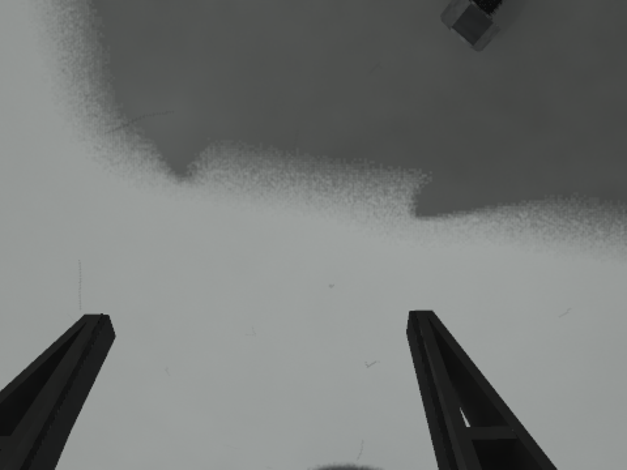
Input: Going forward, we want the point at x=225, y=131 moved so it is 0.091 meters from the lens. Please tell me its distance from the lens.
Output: Looks like 0.118 meters.
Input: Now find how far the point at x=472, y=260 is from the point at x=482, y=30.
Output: Straight line: 0.057 meters.
